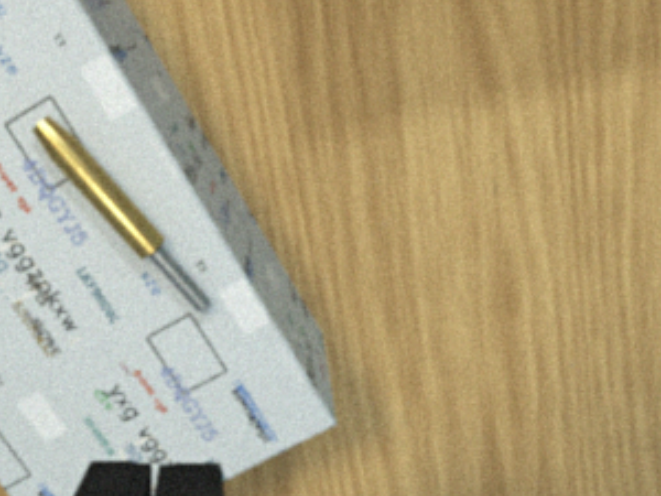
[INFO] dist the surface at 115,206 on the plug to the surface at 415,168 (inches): 4
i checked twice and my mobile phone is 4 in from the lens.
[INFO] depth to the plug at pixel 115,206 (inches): 7
